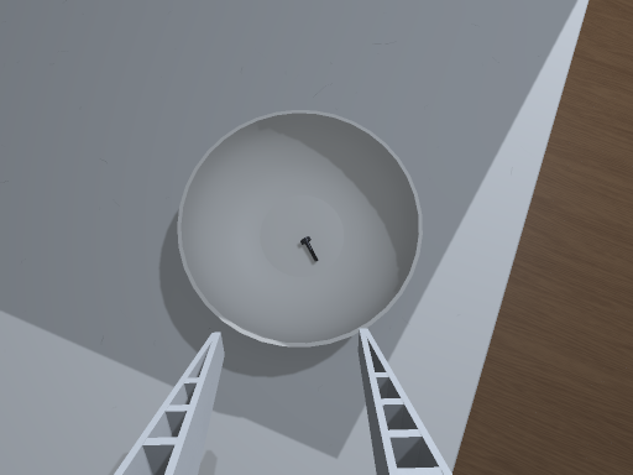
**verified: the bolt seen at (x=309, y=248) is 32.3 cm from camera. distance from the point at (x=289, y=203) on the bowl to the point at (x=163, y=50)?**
It comes to 20.7 cm.

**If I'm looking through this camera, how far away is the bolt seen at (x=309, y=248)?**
The depth is 32.3 cm.

